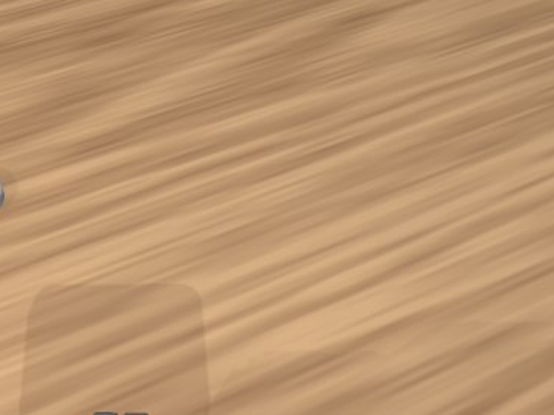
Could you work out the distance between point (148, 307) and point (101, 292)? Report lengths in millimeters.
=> 15 mm.
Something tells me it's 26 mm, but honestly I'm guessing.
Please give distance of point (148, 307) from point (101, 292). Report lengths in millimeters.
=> 15 mm.
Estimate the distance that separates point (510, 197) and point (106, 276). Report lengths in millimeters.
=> 138 mm.
